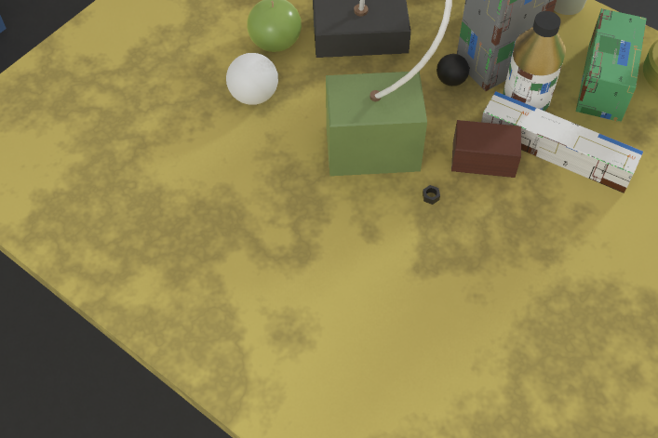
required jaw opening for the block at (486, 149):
80 millimeters
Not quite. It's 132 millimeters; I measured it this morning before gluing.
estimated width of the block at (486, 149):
132 millimeters
